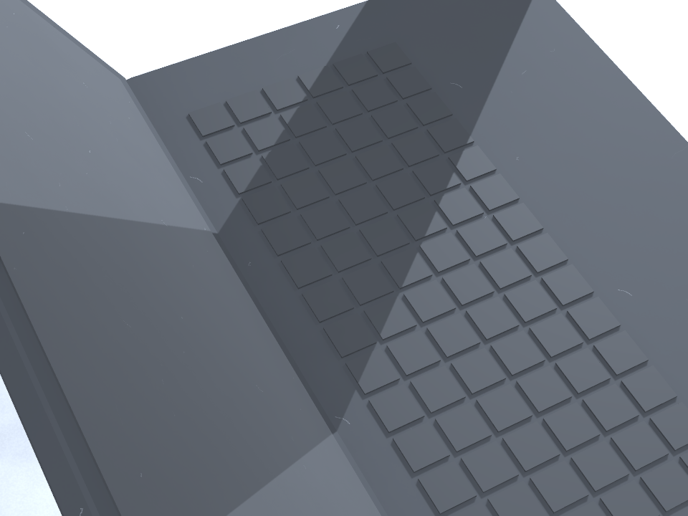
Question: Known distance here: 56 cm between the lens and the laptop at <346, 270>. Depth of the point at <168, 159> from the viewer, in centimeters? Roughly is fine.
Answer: Depth: 58 cm.

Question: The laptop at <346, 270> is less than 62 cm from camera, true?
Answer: Yes.

